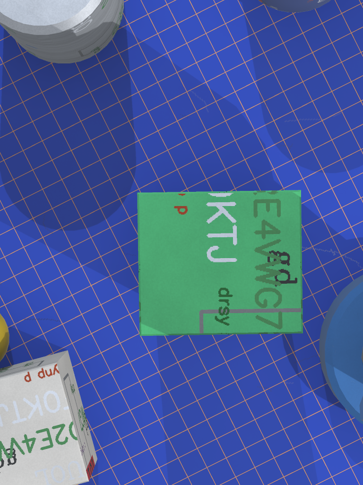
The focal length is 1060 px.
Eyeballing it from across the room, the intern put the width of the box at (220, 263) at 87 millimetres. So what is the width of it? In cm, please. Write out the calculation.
Distance from the camera ≈ 46.4 cm
Edge pixels: (138, 264), (301, 261)
Apparent size = √((301 - 138)² + (264 - 261)²) = 163 px
Real size = distance from the camera × apparent size / focal length = 46.4 × 163 / 1060 = 7.1 cm
